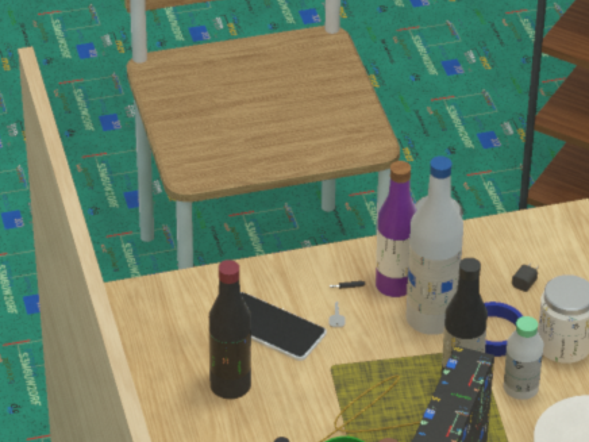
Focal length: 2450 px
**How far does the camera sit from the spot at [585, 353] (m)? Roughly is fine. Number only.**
3.6

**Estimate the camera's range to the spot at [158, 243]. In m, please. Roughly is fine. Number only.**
5

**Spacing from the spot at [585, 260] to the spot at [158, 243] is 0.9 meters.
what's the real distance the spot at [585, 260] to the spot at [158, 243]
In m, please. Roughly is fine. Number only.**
0.9

